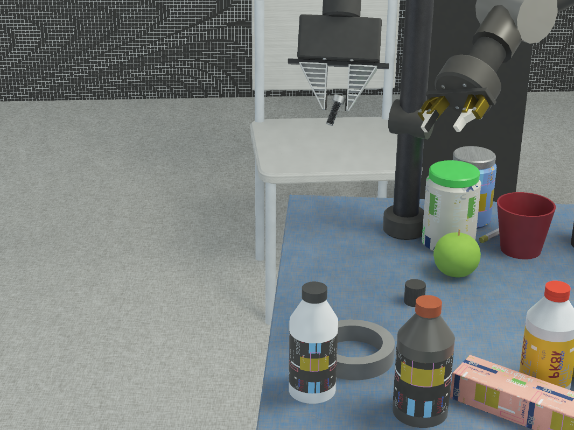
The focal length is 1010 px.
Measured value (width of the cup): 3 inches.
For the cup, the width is 3 inches.
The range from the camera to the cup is 60 inches.
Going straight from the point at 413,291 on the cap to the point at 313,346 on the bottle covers 11 inches.
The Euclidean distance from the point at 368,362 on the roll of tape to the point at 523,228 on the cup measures 16 inches.
